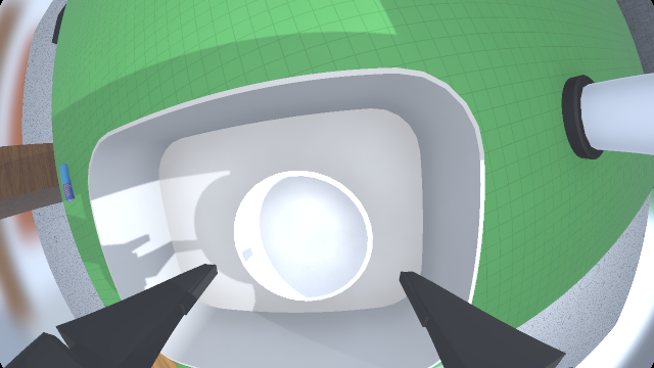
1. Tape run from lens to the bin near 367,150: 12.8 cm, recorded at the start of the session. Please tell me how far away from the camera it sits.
12.8 cm.
